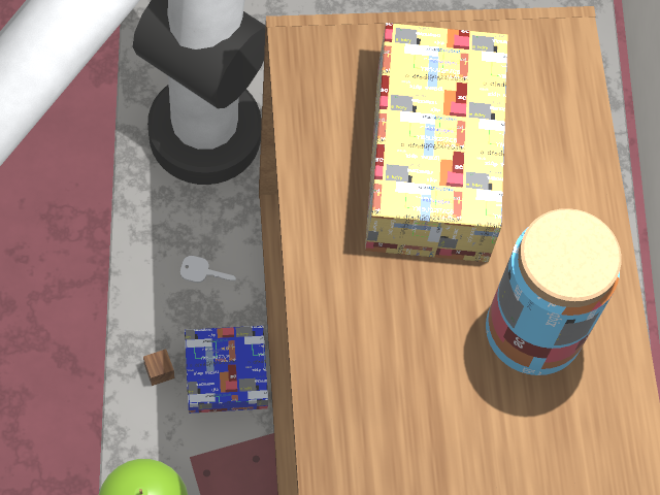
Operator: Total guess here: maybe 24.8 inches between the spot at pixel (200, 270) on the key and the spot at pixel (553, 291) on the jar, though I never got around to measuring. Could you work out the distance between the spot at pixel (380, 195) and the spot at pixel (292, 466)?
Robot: 15.5 inches
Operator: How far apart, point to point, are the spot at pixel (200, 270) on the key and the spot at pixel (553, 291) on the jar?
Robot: 22.5 inches
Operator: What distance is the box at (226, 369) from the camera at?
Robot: 58.7 inches
